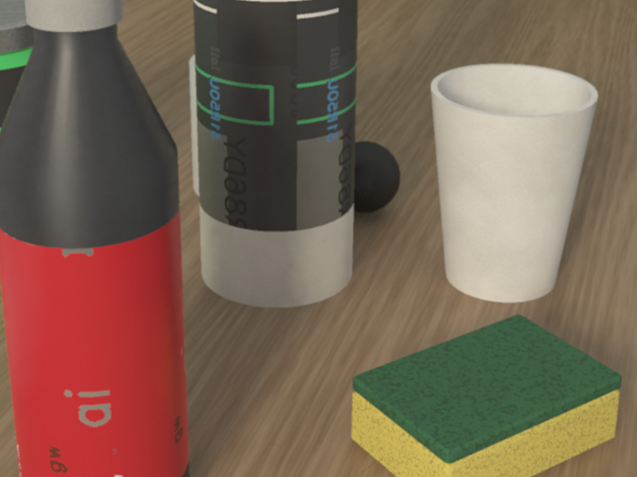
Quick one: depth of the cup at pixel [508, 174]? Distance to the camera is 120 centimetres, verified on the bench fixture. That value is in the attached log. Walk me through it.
Depth ≈ 120.0 cm, as given
There's nothing to calculate: the depth is 120.0 cm.
